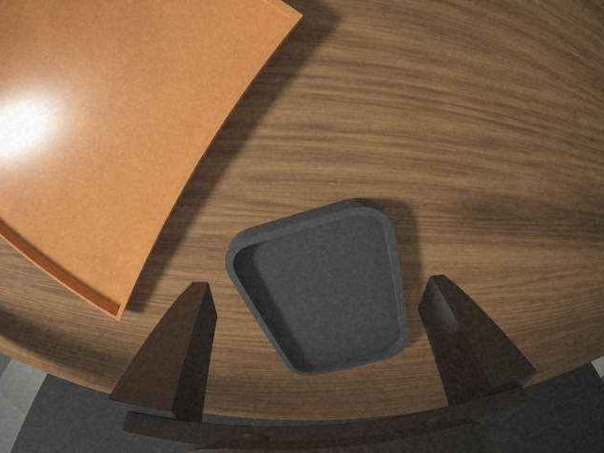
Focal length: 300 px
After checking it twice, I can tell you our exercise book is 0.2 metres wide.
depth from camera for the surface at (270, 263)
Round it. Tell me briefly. That's 0.16 metres.
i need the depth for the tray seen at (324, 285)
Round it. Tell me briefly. Roughly 0.17 metres from the viewpoint.
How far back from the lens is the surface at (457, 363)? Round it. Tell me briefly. 0.07 metres from the camera.
